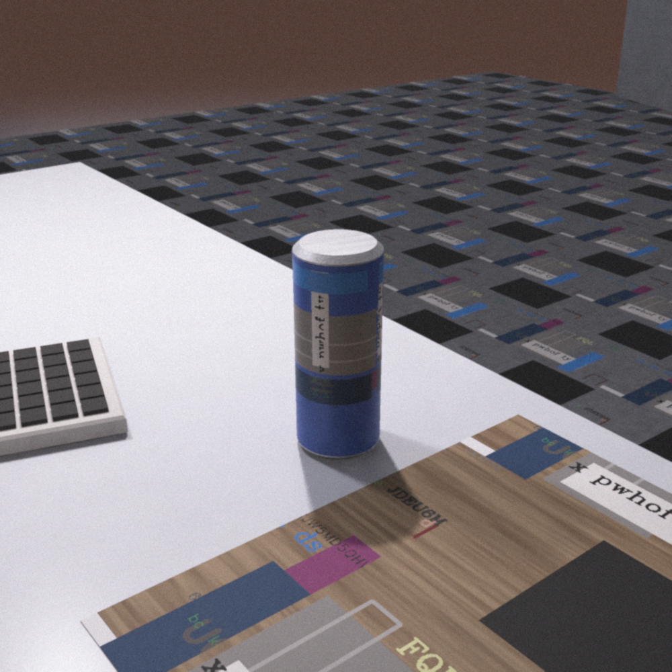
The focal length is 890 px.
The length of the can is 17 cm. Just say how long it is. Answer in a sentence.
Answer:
The longest visible dimension of the can is 17 cm.
